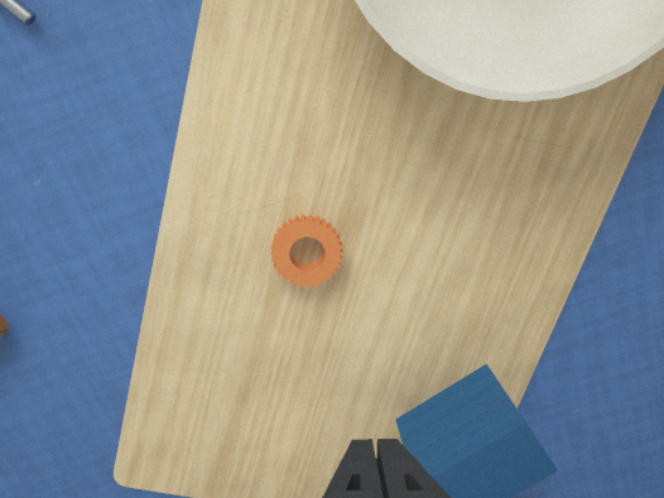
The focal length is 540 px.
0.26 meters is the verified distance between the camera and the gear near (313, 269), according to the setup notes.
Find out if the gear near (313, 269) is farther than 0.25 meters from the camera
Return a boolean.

true

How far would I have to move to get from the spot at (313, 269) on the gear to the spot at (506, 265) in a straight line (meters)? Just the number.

0.1

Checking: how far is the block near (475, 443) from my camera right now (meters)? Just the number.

0.25

